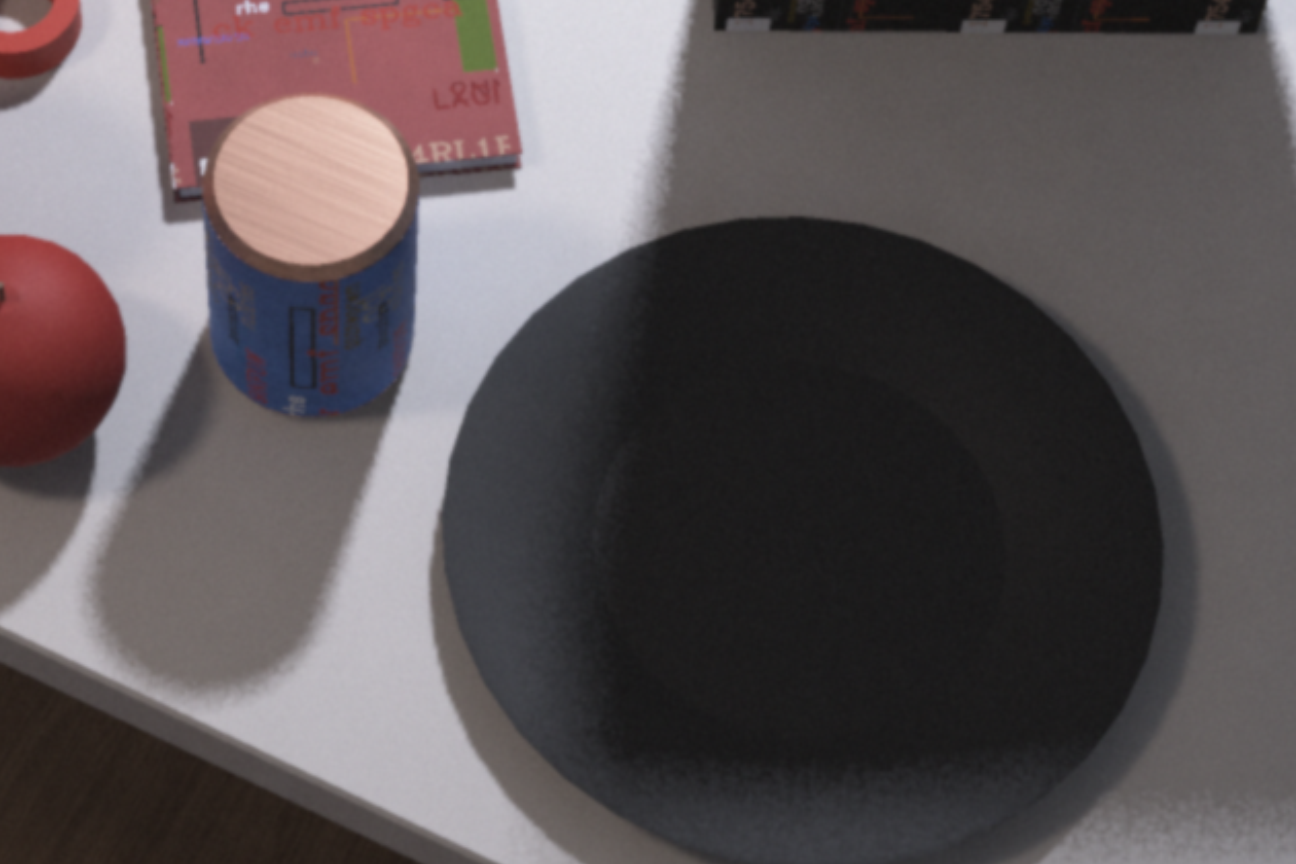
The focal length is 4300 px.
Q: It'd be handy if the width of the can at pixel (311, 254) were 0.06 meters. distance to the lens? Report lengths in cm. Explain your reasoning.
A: Physical size ~ 7.2 cm
Opposite edges: (206, 255), (416, 255)
Apparent size = 416 - 206 = 210 px
Distance = focal length * physical size / apparent size = 4300 * 7.2 / 210 = 147.4 cm
